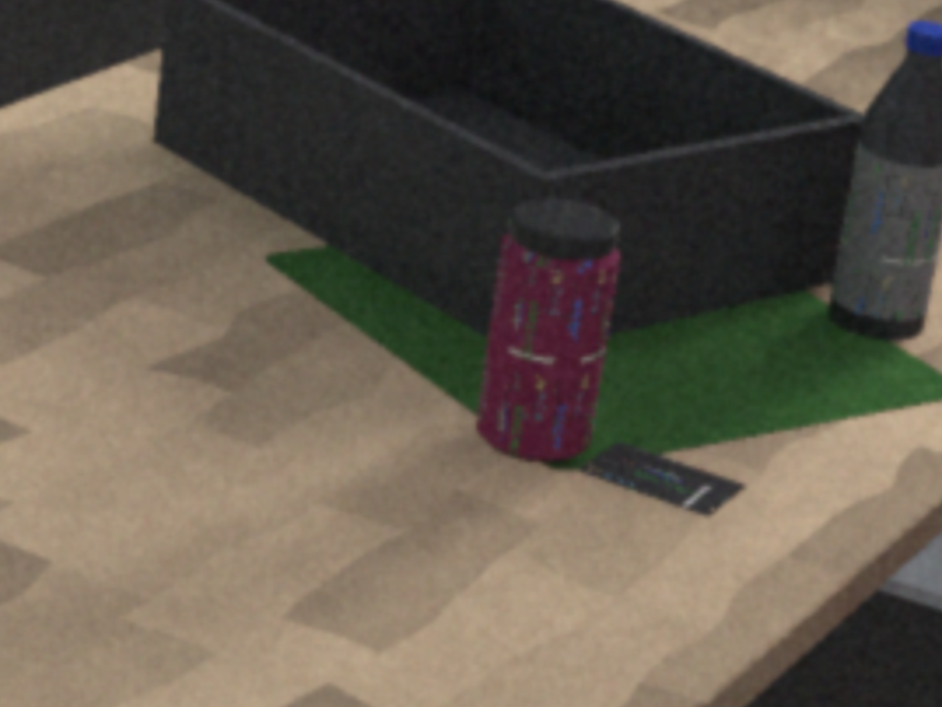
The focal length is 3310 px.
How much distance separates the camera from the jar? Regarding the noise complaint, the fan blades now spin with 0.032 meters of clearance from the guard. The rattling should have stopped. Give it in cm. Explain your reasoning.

True span ≈ 15.4 cm
Opposite edges: (530, 461), (567, 201)
Span in the image = √((567 - 530)² + (461 - 201)²) = 263 px
Depth = focal length × true span / span in the image = 3310 × 15.4 / 263 = 193.8 cm
